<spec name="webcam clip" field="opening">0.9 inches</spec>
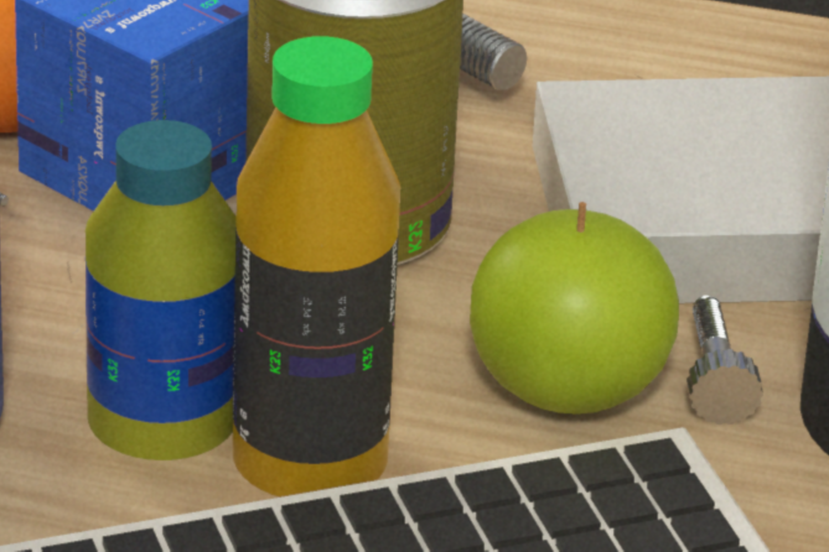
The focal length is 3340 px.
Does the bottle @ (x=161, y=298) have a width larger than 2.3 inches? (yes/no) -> No
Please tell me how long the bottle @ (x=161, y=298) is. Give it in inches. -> 4.4
